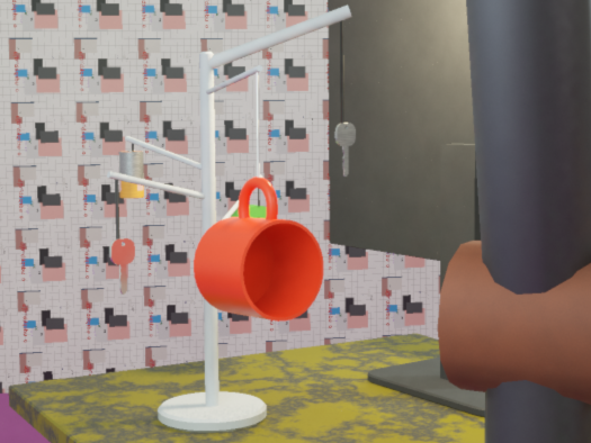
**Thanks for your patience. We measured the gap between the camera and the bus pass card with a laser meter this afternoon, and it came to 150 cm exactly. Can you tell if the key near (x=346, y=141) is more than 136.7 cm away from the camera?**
No

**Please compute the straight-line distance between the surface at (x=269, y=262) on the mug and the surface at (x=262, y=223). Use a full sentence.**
As the crow flies, the surface at (x=269, y=262) on the mug to the surface at (x=262, y=223) is 9.2 cm.

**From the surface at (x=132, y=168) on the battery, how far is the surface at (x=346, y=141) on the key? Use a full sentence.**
The straight-line distance between the surface at (x=132, y=168) on the battery and the surface at (x=346, y=141) on the key is 23.4 cm.

